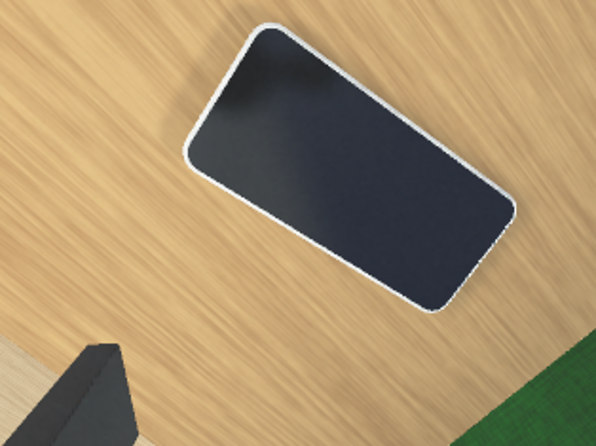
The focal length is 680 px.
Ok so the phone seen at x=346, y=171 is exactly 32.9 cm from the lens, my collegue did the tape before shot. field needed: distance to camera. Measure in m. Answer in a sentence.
The range from the camera to the phone seen at x=346, y=171 is 0.329 metres.
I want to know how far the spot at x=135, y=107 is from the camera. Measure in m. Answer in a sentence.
The spot at x=135, y=107 is at a depth of 0.321 metres.
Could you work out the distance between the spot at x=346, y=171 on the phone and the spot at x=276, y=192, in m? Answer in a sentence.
The direct distance between the spot at x=346, y=171 on the phone and the spot at x=276, y=192 works out to 0.035 metres.
